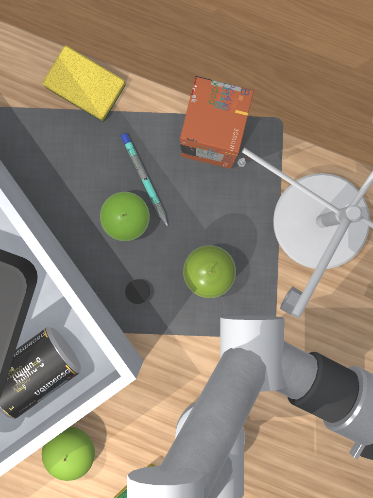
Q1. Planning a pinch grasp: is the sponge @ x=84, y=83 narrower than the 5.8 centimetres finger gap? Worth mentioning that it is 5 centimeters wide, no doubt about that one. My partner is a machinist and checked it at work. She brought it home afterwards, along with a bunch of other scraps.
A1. yes

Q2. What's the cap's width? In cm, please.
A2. 2.6 centimetres

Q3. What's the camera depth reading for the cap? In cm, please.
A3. 91.8 centimetres

